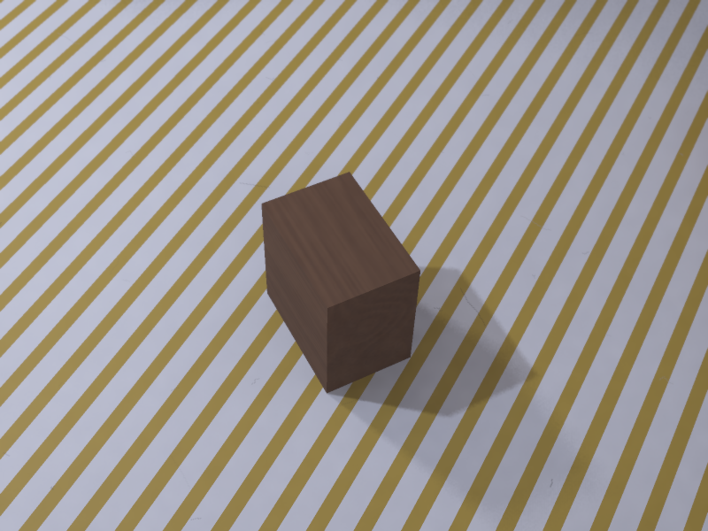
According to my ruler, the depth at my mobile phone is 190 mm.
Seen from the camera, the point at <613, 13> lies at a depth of 432 mm.
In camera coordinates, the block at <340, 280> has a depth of 287 mm.
